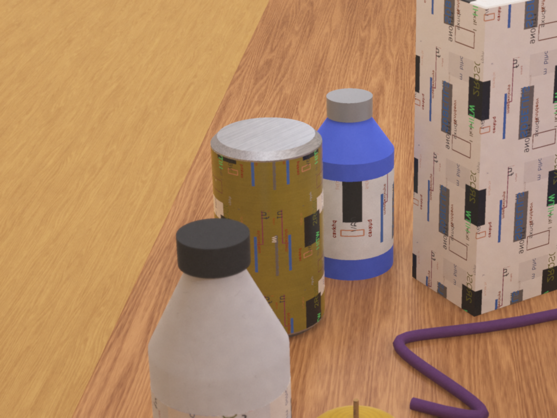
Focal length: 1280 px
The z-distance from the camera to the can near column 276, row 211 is 73.8 cm.
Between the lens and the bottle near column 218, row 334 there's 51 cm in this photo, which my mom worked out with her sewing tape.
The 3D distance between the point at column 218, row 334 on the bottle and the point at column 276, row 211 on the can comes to 23.1 cm.
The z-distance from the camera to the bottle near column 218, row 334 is 51 cm.
